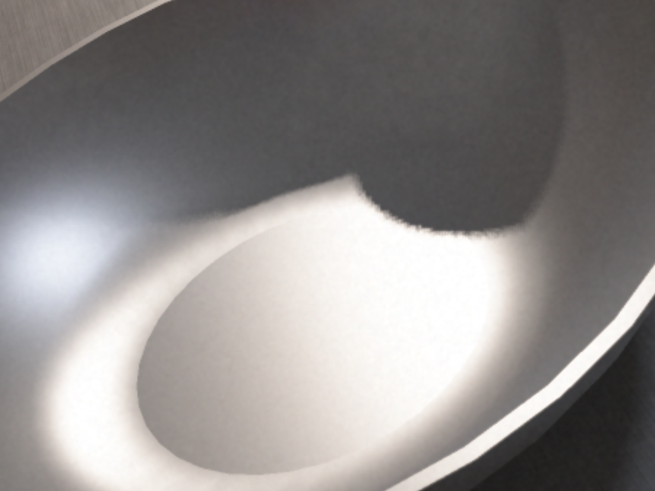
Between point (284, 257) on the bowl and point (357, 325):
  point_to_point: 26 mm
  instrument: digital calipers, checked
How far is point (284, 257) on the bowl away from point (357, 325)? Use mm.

26 mm

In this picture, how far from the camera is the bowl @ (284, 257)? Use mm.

249 mm

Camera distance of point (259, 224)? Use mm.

259 mm

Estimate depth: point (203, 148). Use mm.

268 mm

